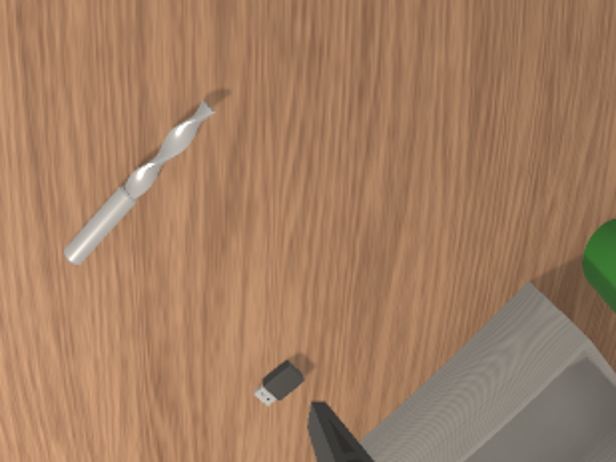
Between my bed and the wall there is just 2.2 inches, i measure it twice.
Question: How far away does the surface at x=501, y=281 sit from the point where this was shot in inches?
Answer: 17.4 inches

